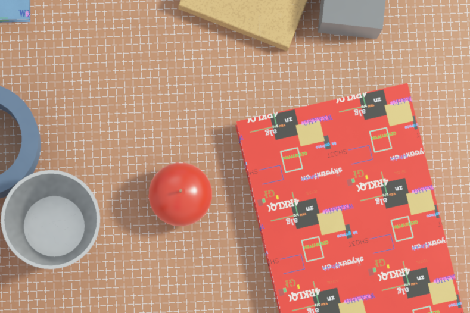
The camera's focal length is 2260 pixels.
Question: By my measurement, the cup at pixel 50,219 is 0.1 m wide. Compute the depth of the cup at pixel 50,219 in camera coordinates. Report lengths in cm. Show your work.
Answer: Actual size ~ 10.0 cm (given)
Endpoints: (1, 219), (99, 219)
Apparent size = 99 - 1 = 98 px
Distance = focal length * actual size / apparent size = 2260 * 10.0 / 98 = 230.6 cm
